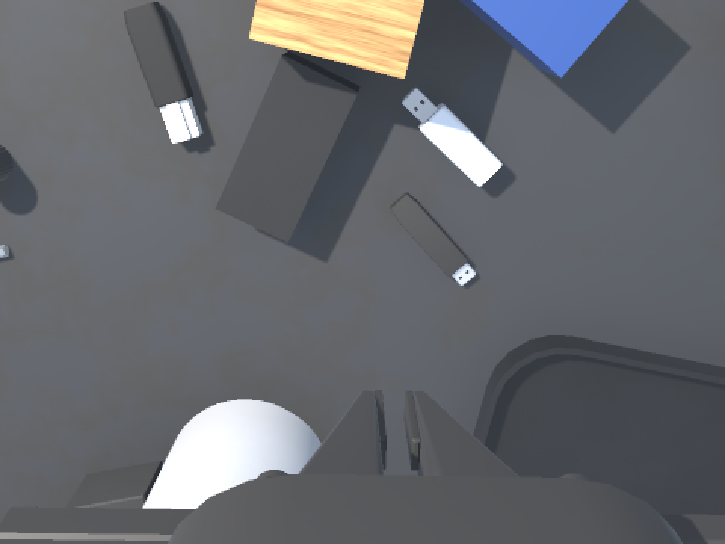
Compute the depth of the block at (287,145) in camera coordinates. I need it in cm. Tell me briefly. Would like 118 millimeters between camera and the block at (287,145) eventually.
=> Somewhere near 31.3 centimetres.
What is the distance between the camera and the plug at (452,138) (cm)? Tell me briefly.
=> Roughly 32.2 centimetres.
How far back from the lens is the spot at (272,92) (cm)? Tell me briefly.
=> About 30.8 centimetres.
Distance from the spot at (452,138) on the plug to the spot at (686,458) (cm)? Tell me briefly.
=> roughly 18.1 centimetres
